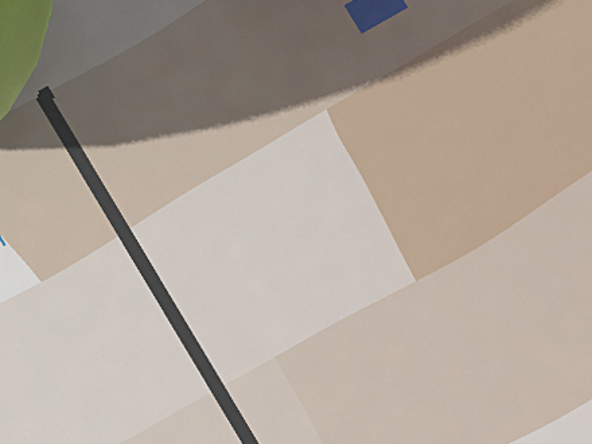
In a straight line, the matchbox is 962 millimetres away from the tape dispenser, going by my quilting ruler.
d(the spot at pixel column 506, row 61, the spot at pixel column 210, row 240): 58 millimetres.
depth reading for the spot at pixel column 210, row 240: 857 millimetres.
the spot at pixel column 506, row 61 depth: 865 millimetres.
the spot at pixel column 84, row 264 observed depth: 855 millimetres.
